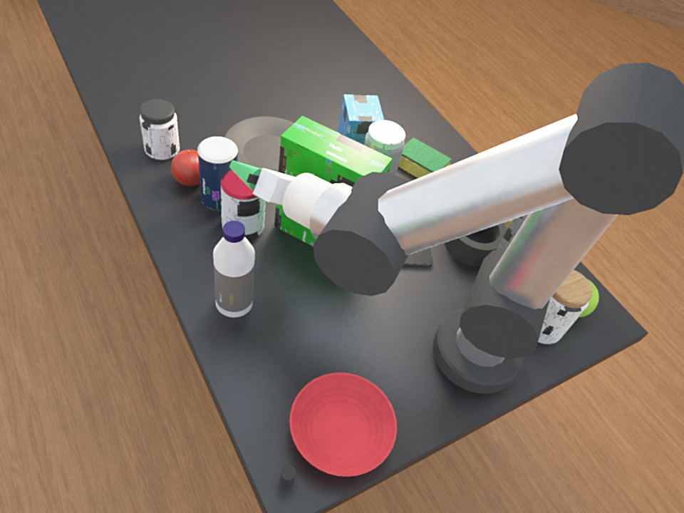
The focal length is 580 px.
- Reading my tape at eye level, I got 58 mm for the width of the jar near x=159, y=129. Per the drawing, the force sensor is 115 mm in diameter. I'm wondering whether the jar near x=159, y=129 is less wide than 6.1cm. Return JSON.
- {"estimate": true}
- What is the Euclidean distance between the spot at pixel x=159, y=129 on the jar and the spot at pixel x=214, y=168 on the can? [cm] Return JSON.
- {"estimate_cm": 15.3}
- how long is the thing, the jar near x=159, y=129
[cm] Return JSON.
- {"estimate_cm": 10.1}
